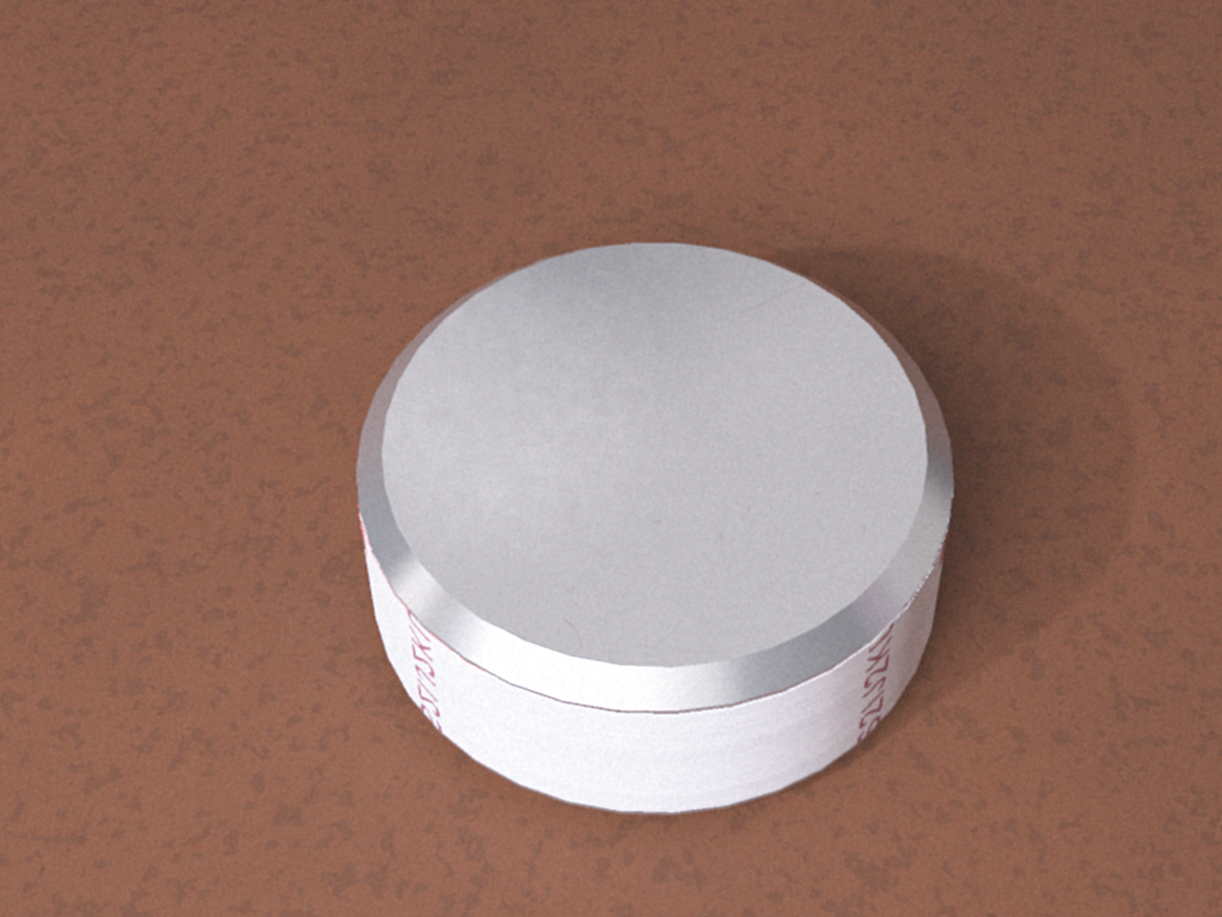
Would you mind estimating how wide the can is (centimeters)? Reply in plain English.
Edge to edge, the can spans 8.1cm.
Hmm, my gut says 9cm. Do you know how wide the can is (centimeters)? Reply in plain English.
The true width of the can is 8.1cm.
